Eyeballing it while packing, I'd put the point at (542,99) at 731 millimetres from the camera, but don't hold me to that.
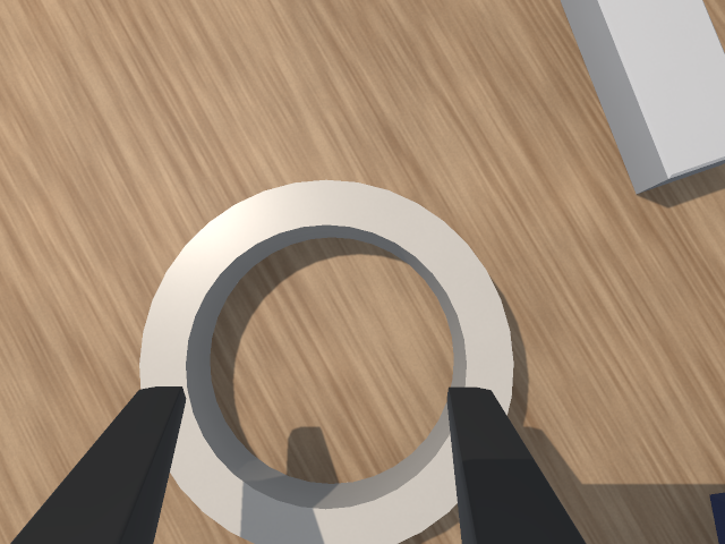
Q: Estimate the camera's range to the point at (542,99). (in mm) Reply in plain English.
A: I'd estimate 188 millimetres.
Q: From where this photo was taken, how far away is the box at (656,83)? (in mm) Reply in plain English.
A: I'd say 165 millimetres.
